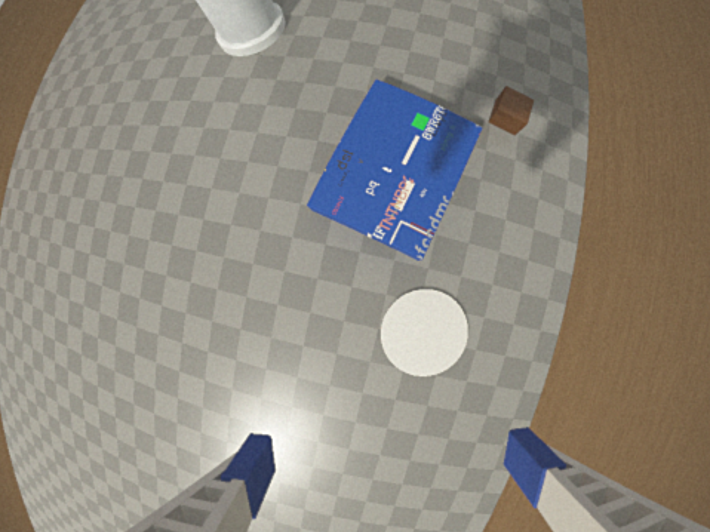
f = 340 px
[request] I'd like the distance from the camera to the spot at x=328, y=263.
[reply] 343 mm
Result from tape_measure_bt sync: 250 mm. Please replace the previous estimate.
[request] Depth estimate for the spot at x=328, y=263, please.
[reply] 250 mm
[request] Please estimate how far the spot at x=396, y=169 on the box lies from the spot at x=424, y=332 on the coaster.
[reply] 120 mm
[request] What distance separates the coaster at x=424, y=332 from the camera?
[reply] 242 mm
